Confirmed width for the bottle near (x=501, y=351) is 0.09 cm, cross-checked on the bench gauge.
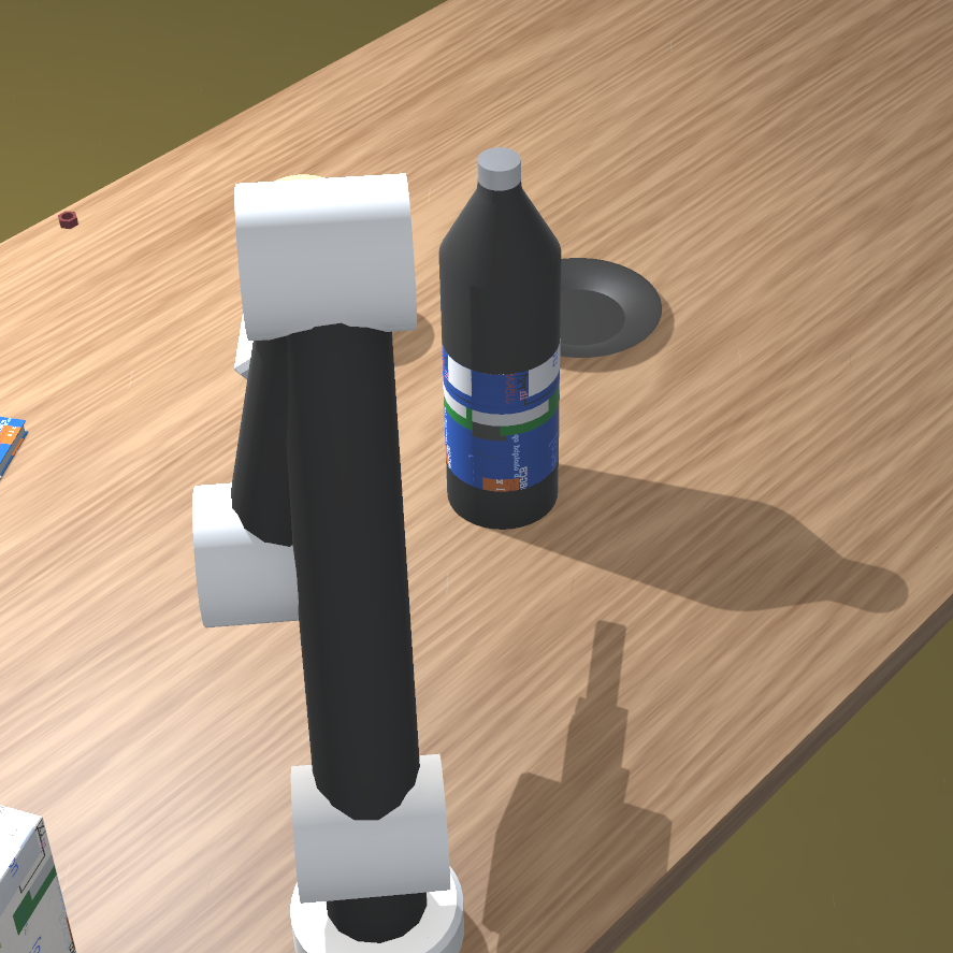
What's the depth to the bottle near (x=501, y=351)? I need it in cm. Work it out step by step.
0.09 cm can't be right, so I'll go by the picture.
Actual size: about 8.6 cm
Endpoints: (442, 338), (560, 338)
Size in pixels = 560 - 442 = 118 px
Focal length: about 2050 px
Depth = focal length * actual size / size in pixels = 2050 * 8.6 / 118 = 149.4 cm
